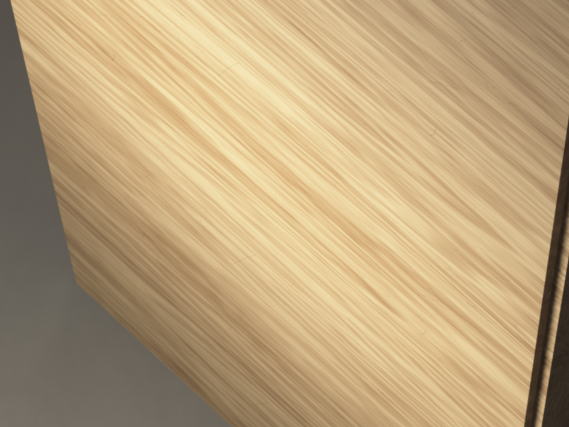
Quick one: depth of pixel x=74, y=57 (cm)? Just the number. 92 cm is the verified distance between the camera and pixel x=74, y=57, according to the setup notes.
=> 92
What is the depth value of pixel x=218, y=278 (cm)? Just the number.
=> 97.7
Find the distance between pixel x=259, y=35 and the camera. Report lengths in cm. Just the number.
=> 77.3
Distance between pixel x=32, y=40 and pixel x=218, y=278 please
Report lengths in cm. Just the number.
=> 10.6
